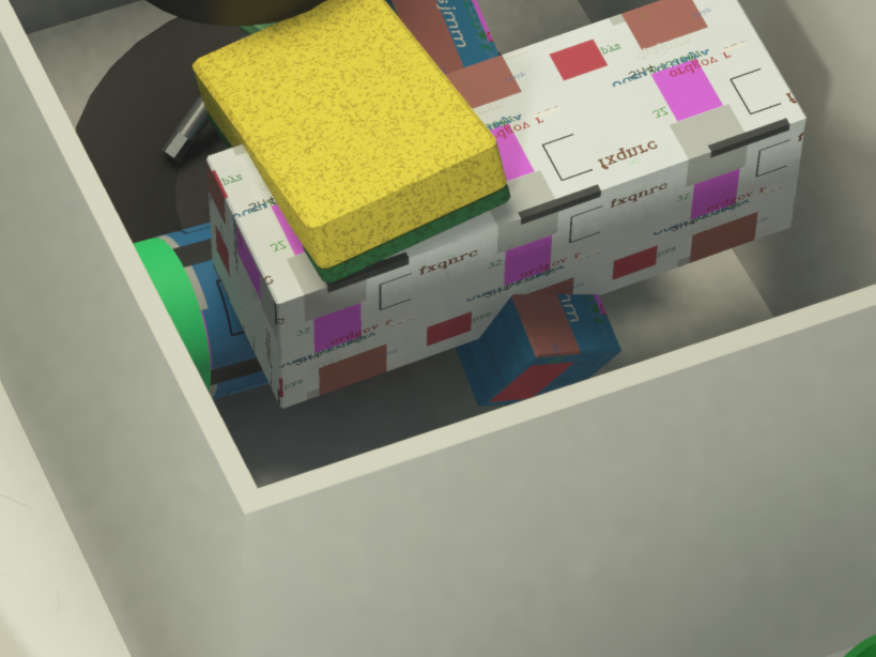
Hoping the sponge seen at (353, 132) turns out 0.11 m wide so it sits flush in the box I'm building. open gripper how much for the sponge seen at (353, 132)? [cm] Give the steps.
Depth: about 150.9 cm
Opposite edges: (260, 173), (451, 84)
Apparent span = sqrt((451 - 260)^2 + (173 - 84)^2) = 211 px
Focal length: about 4280 px
Real span = depth * apparent span / focal length = 150.9 * 211 / 4280 = 7.4 cm
